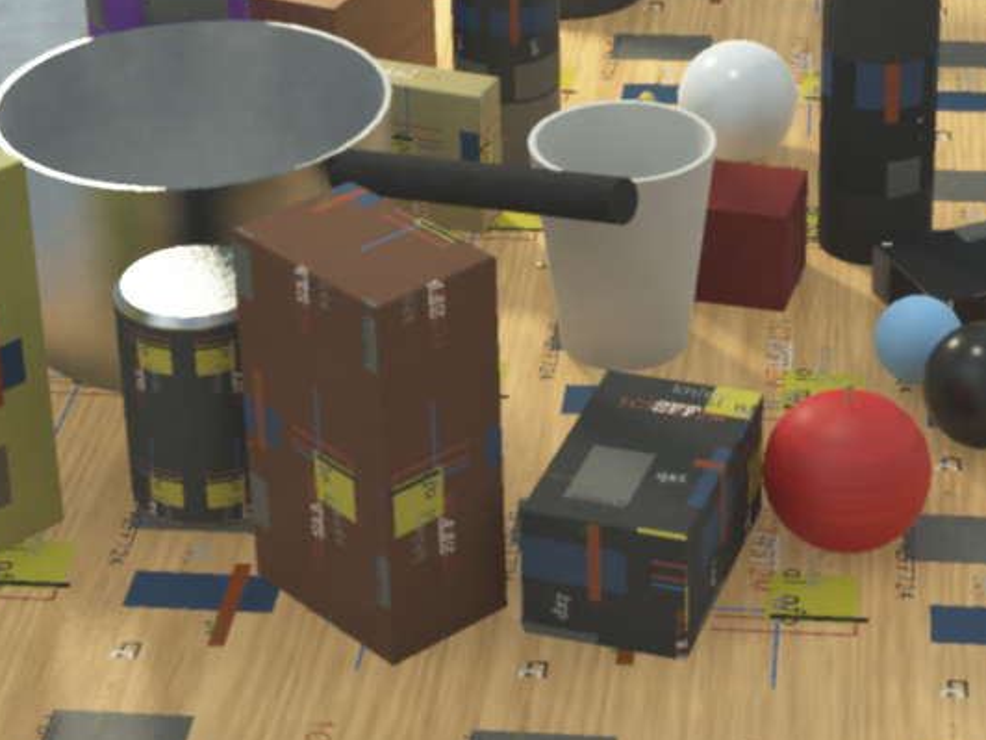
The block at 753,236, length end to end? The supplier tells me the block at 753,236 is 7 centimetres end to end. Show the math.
Physical size ~ 7.0 cm (as stated)
So the length is 7.0 cm.
